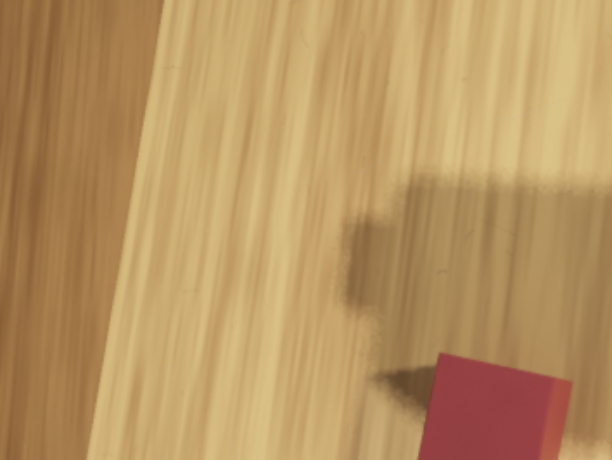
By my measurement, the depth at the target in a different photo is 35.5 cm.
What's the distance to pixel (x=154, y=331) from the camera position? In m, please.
0.373m
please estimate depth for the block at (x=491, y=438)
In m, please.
0.271m
